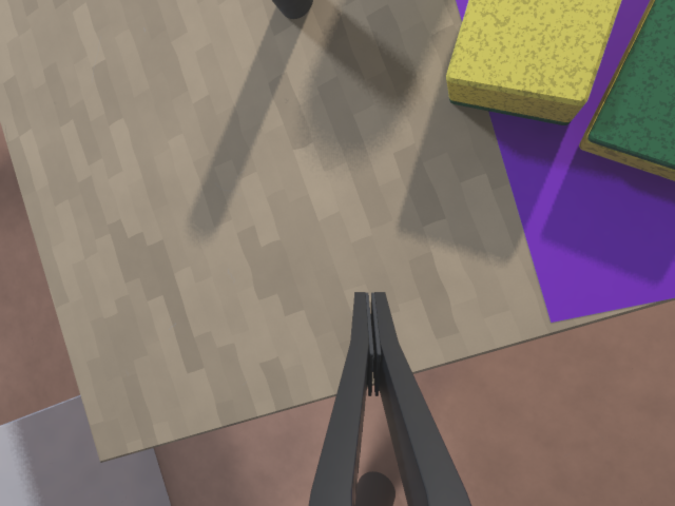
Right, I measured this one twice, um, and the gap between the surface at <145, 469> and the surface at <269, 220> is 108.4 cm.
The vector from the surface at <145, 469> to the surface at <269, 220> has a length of 108.4 cm.
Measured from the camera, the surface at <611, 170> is 24.5 cm away.
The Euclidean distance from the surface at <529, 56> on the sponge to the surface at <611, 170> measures 8.4 cm.
